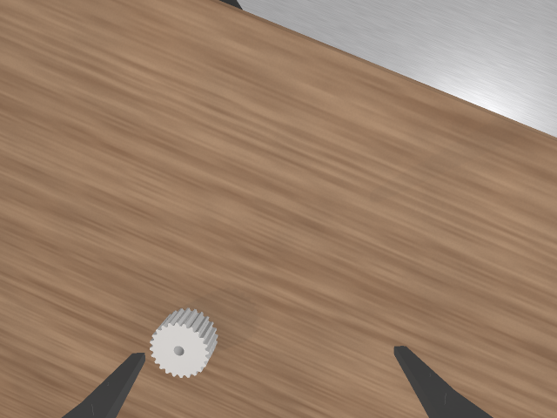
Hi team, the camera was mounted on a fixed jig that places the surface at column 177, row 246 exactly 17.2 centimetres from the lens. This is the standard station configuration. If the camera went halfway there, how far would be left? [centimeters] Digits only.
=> 8.6
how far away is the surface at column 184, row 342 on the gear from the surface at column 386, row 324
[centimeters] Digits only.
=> 9.8
